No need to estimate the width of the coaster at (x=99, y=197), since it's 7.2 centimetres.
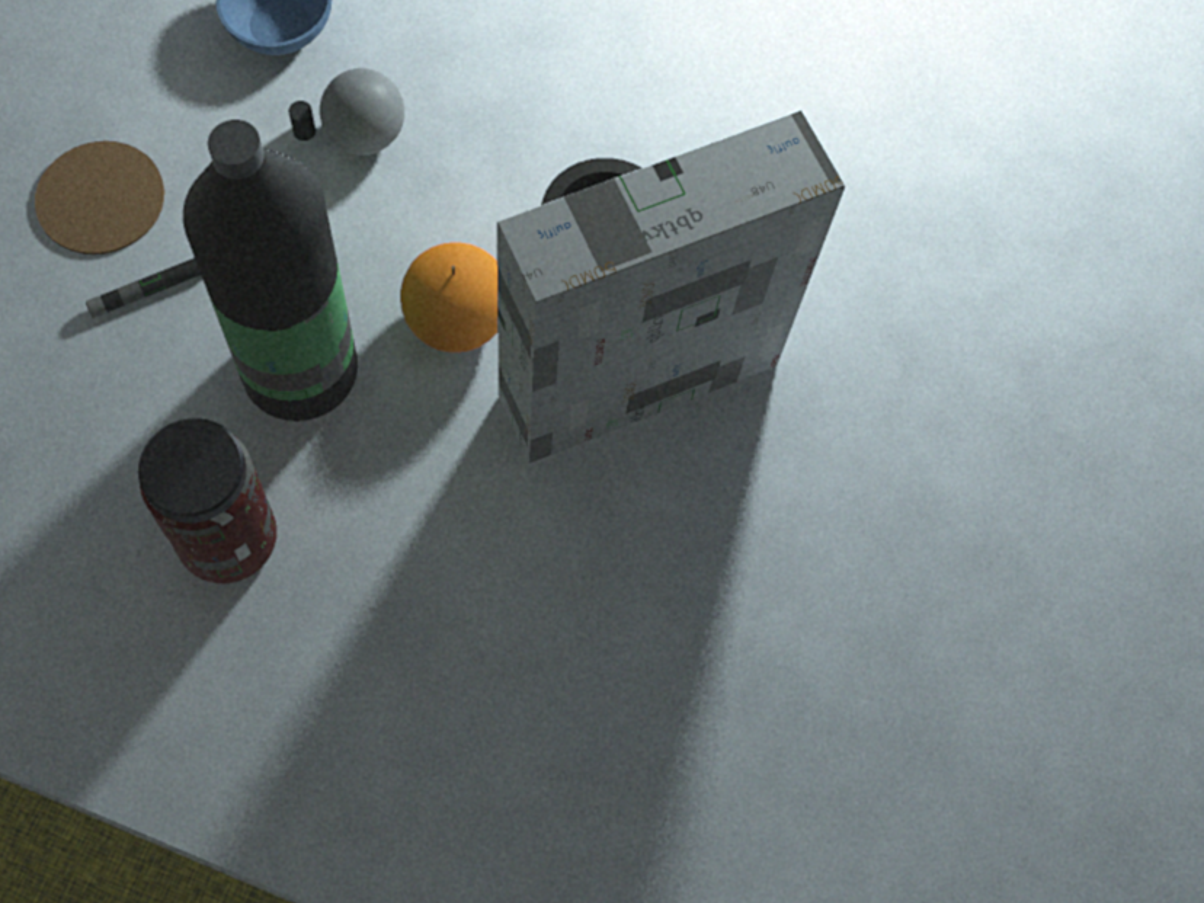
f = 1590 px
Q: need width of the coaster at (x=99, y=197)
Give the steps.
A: Real size = 7.2 cm (from the question)
No estimate is needed, so the answer is 7.2 cm.
